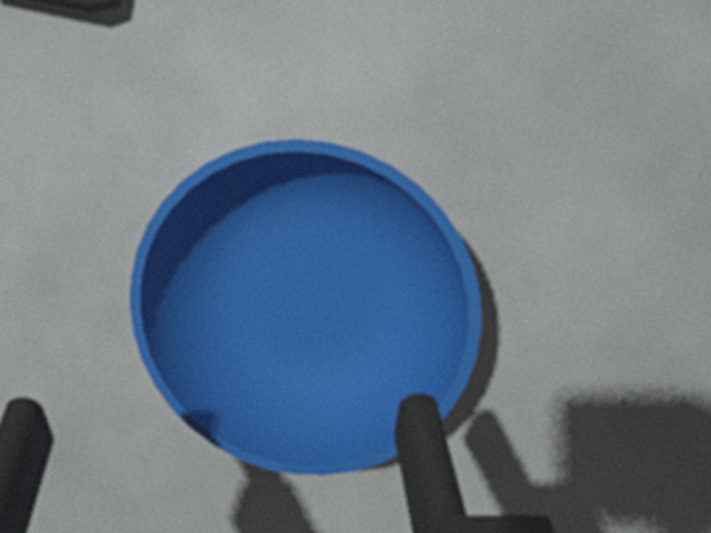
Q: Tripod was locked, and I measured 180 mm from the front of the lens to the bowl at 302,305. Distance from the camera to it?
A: 180 mm
